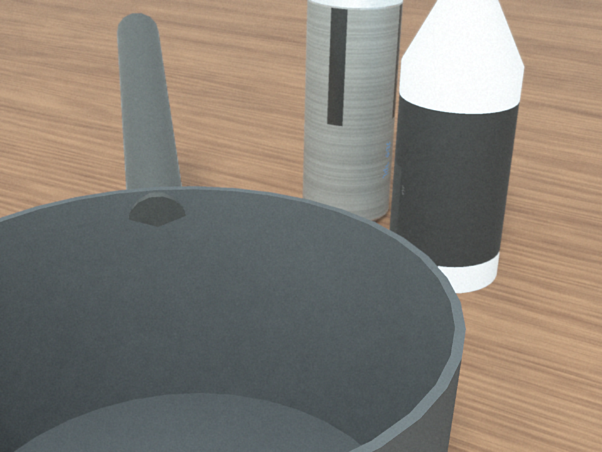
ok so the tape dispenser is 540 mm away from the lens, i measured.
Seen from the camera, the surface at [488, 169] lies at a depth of 430 mm.
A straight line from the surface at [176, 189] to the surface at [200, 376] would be 83 mm long.
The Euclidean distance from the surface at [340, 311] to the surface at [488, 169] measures 140 mm.
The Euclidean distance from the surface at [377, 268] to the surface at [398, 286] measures 12 mm.
